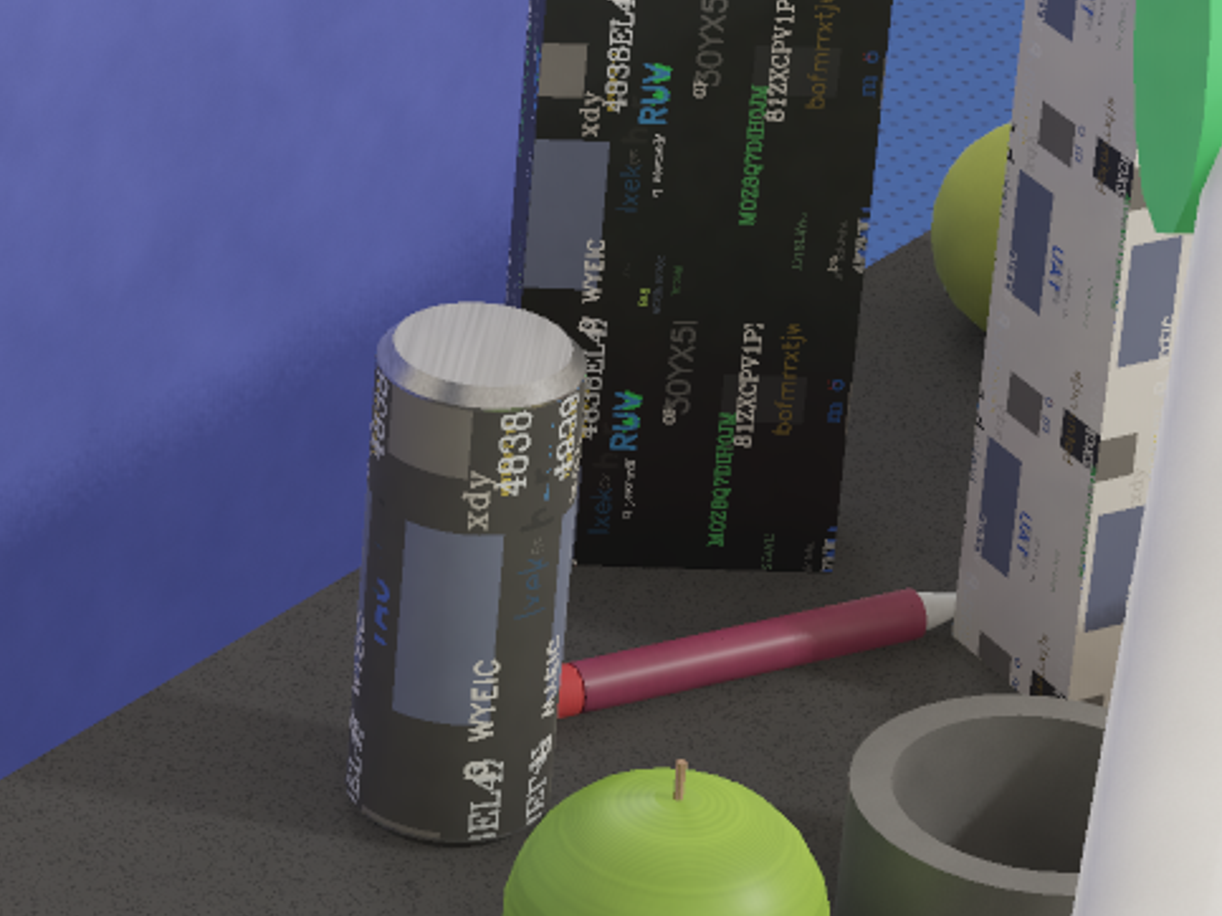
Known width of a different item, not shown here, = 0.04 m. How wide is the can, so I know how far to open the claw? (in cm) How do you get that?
Depth: about 195.4 cm
Edges: (363, 568), (567, 582)
Span in pixels = sqrt((567 - 363)^2 + (582 - 568)^2) = 204 px
Focal length: about 7760 px
True span = depth * span in pixels / focal length = 195.4 * 204 / 7760 = 5.1 cm
